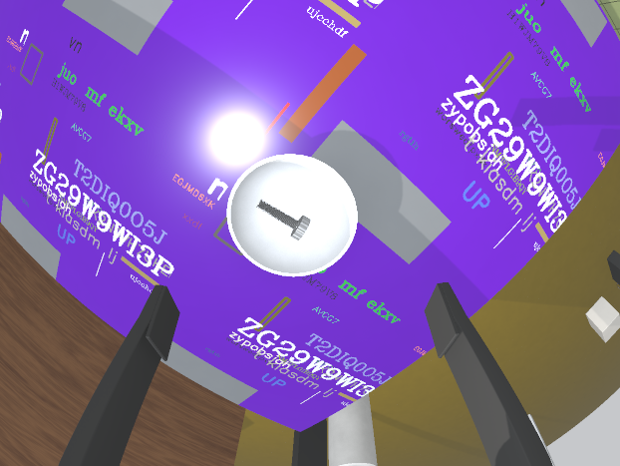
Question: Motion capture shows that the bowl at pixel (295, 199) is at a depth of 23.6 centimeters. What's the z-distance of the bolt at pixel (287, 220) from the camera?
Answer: 22.9 centimeters

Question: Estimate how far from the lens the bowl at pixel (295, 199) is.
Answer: 23.6 centimeters

